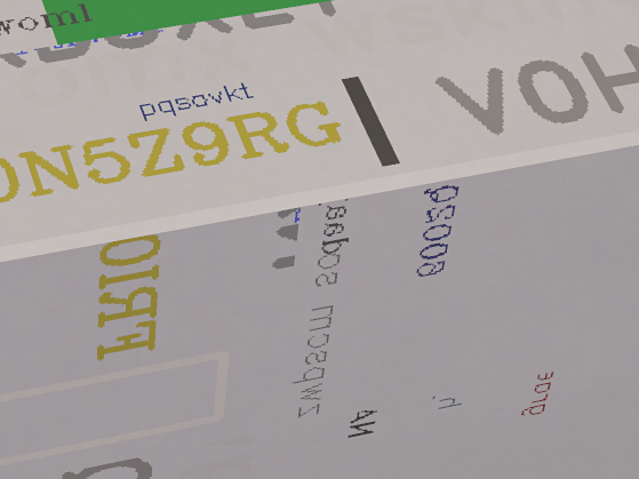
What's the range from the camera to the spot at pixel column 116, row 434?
7.7 inches
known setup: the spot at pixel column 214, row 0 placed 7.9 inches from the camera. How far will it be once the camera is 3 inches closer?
4.9 inches
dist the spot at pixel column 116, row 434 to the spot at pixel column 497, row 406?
1.5 inches
